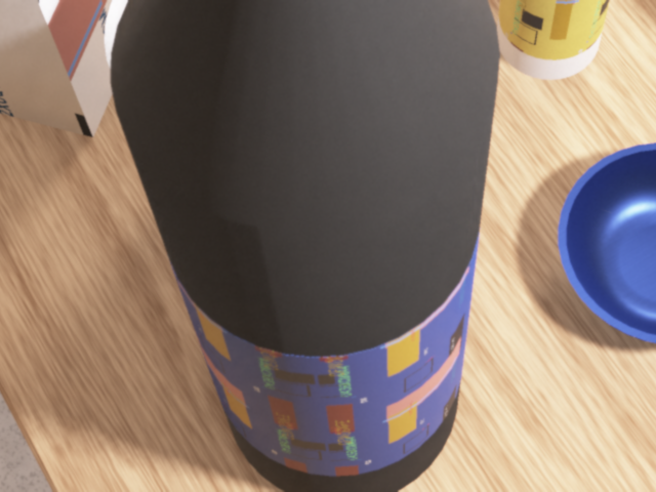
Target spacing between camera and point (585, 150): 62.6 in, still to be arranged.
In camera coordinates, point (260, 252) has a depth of 12.1 in.
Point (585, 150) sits 22.1 in from the camera.
